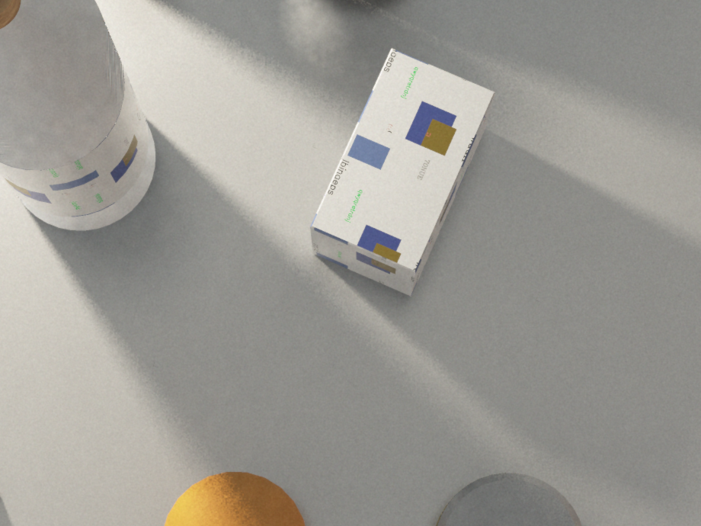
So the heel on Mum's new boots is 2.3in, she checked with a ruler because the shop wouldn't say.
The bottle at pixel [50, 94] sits 34in from the camera.
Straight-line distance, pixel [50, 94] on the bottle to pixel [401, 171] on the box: 9.3in.
